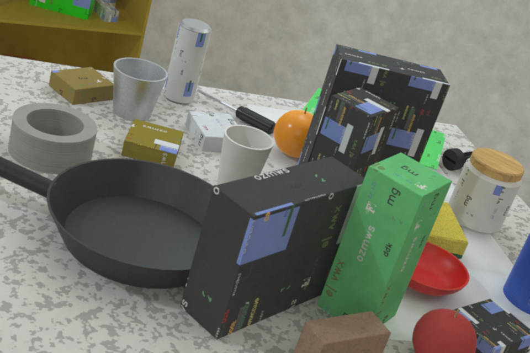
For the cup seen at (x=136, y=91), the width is 2.8 inches.
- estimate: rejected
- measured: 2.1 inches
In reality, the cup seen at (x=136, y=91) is 2.1 inches wide.
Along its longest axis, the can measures 4.1 inches.
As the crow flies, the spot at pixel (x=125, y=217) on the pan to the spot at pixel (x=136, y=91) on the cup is 8.1 inches.
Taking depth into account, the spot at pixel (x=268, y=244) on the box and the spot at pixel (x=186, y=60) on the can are 16.4 inches apart.
